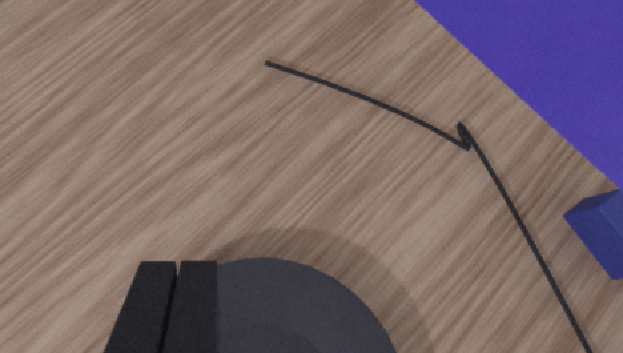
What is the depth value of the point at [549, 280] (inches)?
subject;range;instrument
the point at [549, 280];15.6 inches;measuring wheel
15.6 inches
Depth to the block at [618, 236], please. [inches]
14.9 inches
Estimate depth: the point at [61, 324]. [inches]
12.5 inches
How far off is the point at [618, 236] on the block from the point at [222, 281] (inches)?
10.2 inches
